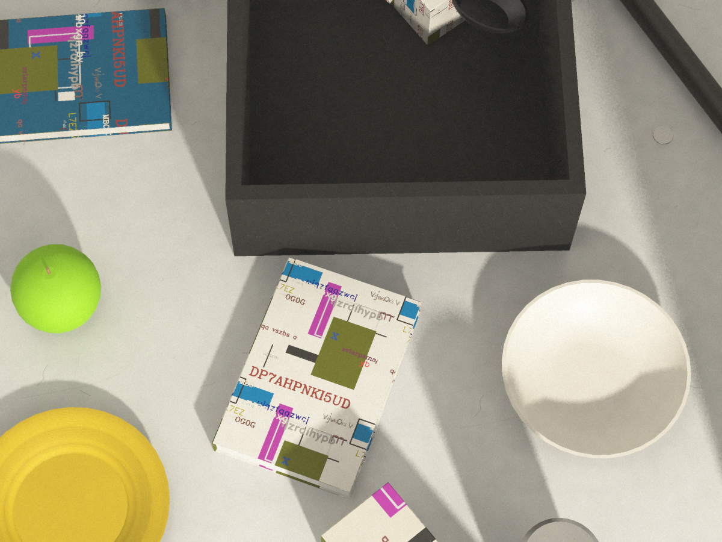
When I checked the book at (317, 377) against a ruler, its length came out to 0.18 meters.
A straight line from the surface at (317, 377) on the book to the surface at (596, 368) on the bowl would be 0.24 meters long.
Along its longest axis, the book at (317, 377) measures 0.18 meters.
